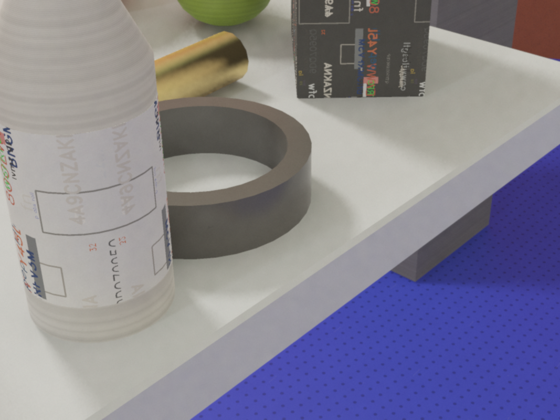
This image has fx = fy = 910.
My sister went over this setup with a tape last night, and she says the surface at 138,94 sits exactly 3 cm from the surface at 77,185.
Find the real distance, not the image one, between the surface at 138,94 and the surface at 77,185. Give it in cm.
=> 3 cm.
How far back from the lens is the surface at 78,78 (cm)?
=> Roughly 24 cm.
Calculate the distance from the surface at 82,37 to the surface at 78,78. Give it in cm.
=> Roughly 1 cm.
